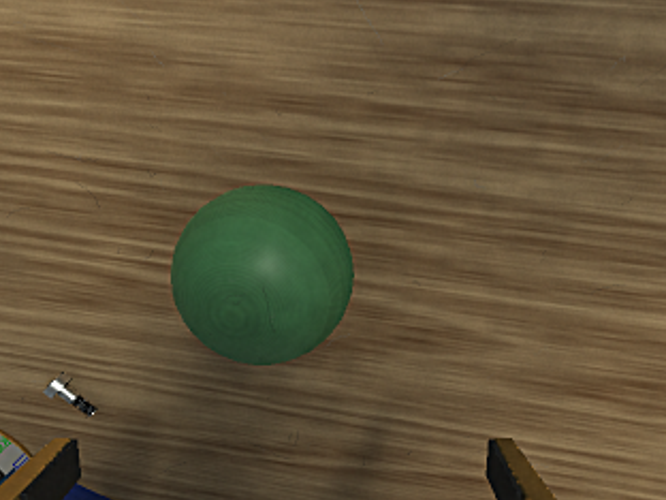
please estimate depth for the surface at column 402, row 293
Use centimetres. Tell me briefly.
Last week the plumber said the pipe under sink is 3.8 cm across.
Its depth is about 18 cm.

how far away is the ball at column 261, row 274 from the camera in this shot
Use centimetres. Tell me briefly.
Close to 12.7 cm.

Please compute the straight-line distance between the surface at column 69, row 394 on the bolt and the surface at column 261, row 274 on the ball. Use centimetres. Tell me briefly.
The distance is about 14.7 cm.

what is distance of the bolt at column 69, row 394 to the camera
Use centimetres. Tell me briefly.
Close to 21.9 cm.

